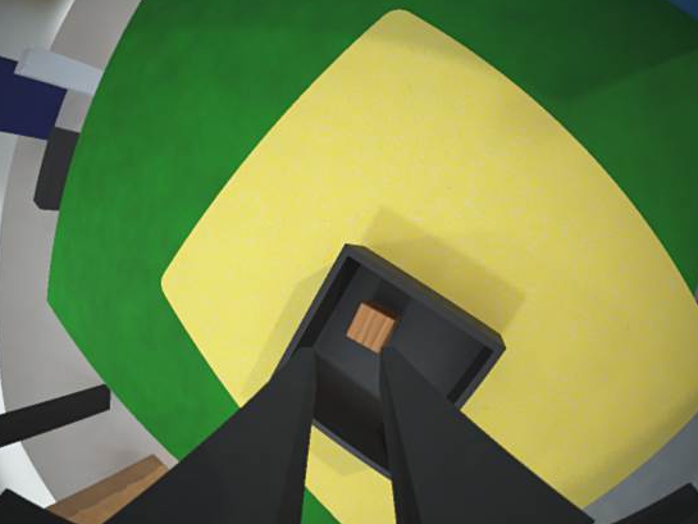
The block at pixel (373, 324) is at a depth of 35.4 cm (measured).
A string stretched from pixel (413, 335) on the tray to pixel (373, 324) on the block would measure 5.7 cm.
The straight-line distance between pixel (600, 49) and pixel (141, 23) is 94.2 cm.
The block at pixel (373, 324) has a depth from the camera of 35.4 cm.
